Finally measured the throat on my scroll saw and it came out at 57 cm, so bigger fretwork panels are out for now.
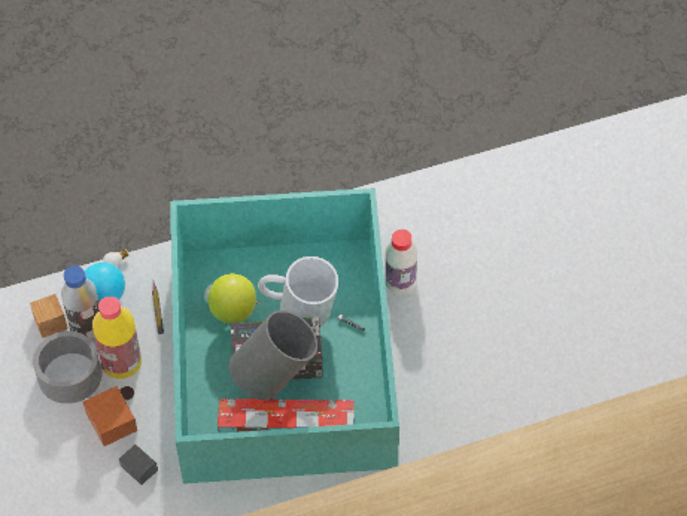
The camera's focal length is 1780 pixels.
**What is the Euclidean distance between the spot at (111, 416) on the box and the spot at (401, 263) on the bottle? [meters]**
0.47 m

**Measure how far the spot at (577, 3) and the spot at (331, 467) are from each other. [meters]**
1.86 m

